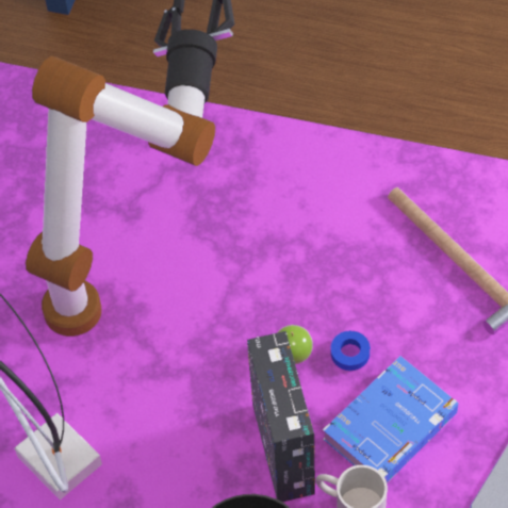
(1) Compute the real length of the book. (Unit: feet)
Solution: 0.6 ft.
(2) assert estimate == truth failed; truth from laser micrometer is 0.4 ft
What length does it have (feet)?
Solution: 0.4 ft.
